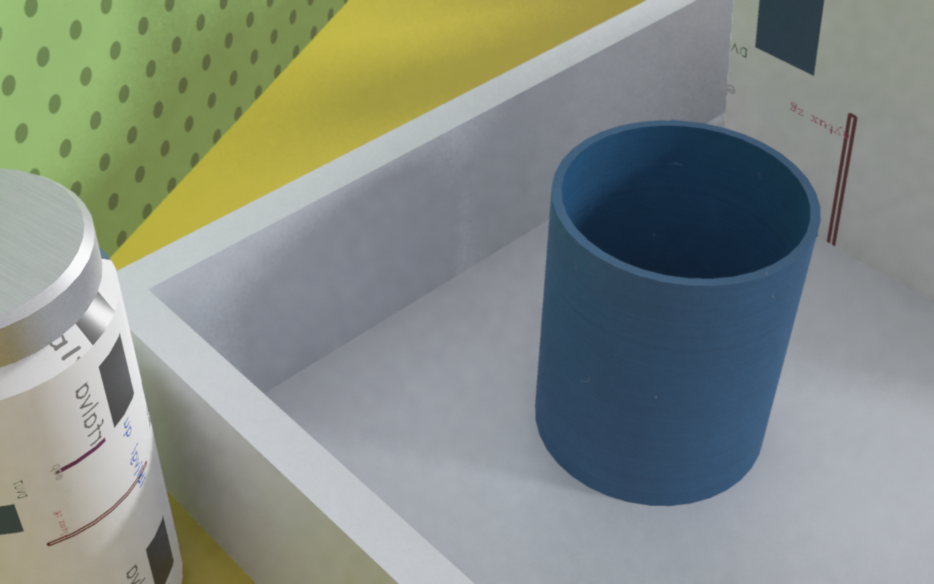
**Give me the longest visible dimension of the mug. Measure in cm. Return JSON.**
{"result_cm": 12.6}

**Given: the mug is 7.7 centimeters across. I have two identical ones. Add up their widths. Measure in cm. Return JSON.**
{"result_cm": 15.4}

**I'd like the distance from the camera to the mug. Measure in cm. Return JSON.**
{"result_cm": 36.8}

